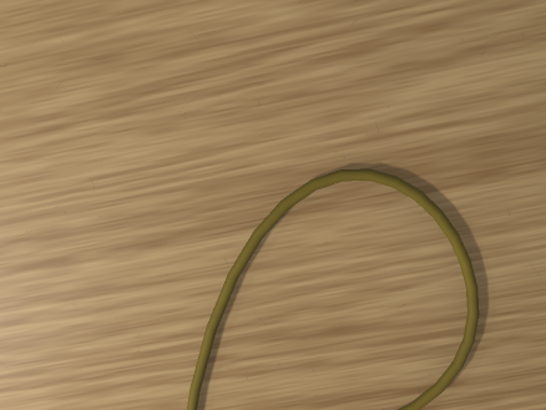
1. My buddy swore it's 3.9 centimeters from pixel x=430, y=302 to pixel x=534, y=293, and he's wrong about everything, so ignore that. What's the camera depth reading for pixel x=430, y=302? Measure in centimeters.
30.6 centimeters.
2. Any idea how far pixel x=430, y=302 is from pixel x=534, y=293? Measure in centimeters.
5.7 centimeters.
